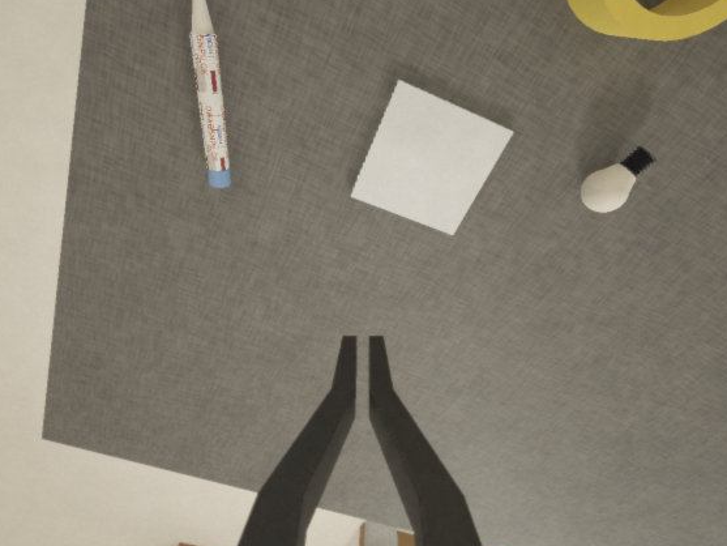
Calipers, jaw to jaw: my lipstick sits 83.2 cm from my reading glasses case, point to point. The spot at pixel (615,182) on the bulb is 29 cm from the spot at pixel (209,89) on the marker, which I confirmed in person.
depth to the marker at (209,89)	27.2 cm
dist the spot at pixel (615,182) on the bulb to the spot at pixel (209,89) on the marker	29 cm
